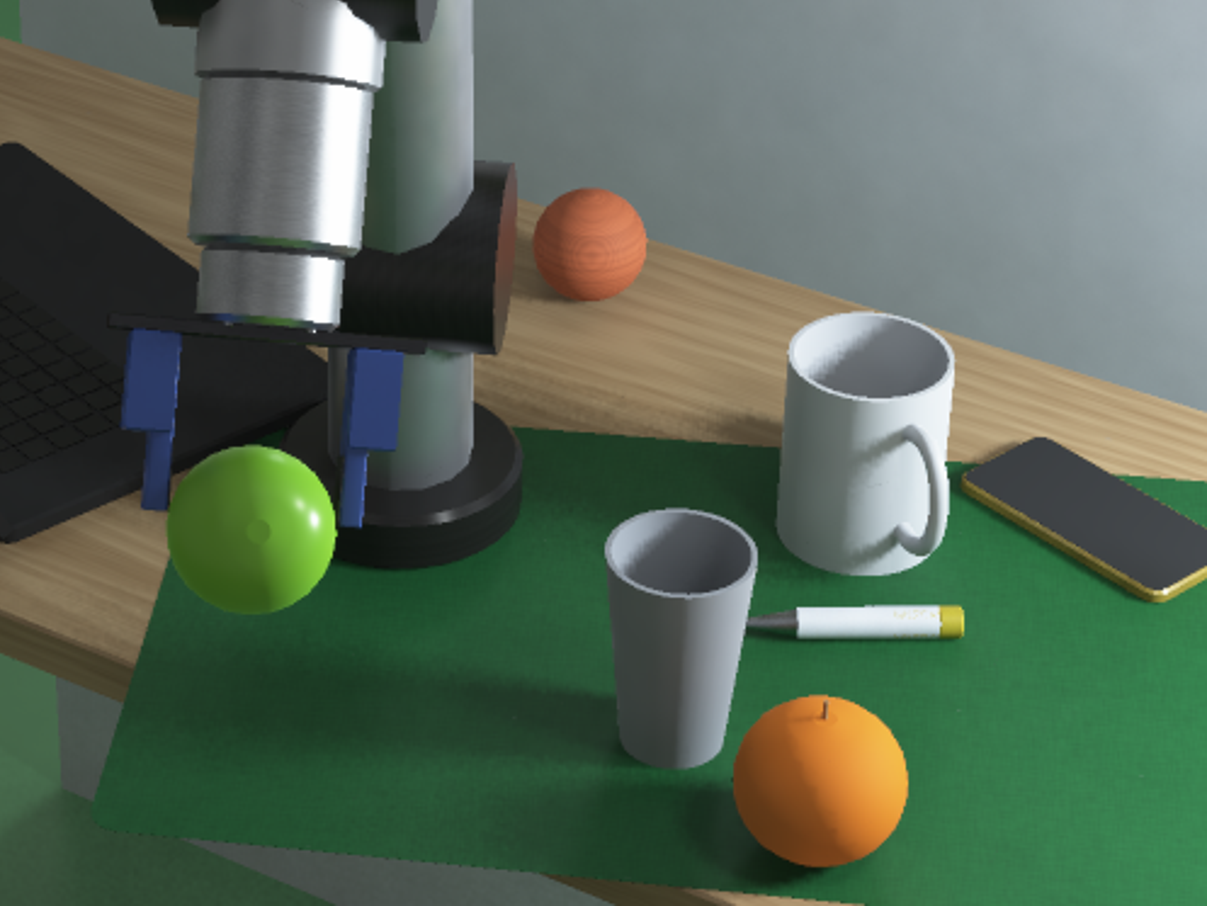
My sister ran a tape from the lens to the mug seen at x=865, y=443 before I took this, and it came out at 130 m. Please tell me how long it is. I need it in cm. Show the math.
130 m can't be right, so I'll go by the picture.
Distance ~ 203.5 cm
Opposite edges: (860, 574), (870, 315)
Size in pixels = sqrt((870 - 860)**2 + (574 - 315)**2) = 259 px
Focal length ~ 3840 px
Real size = distance * size in pixels / focal length = 203.5 * 259 / 3840 = 13.7 cm
